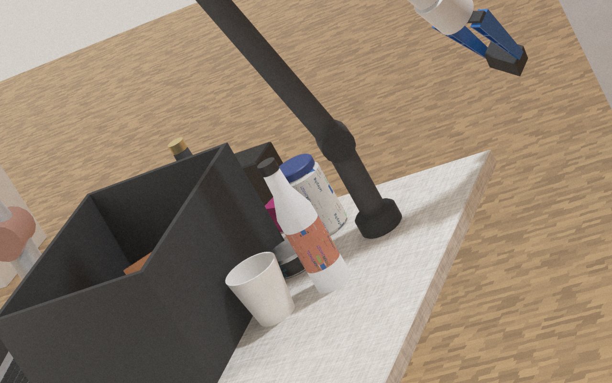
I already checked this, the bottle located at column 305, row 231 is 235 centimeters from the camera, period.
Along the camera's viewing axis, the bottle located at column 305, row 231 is 235 centimeters out.
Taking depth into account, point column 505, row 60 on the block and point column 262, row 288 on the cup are 48 centimeters apart.
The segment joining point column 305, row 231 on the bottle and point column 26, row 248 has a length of 70 centimeters.
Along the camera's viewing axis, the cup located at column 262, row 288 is 235 centimeters out.
